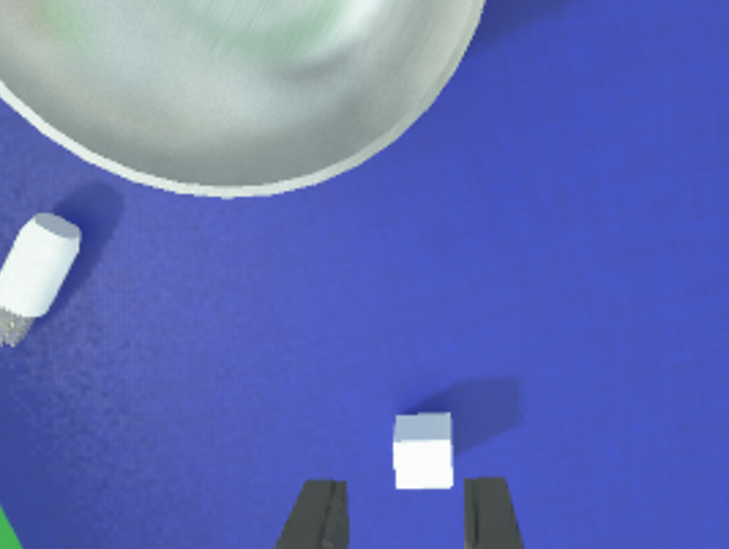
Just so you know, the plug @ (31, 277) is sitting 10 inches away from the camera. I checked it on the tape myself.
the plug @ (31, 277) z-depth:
10 inches
